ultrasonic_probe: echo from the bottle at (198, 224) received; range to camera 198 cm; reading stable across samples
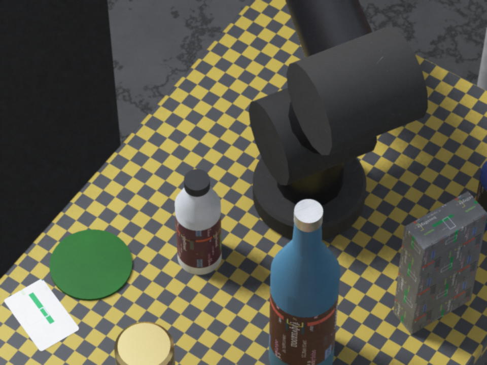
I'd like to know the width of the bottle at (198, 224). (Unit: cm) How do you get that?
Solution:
Distance from the camera ≈ 198.0 cm, as given
Opposite edges: (175, 222), (220, 220)
Size in the image = √((220 - 175)² + (222 - 220)²) = 45 px
Focal length ≈ 1830 px
Real size = distance from the camera · size in the image / focal length = 198.0 · 45 / 1830 = 4.9 cm
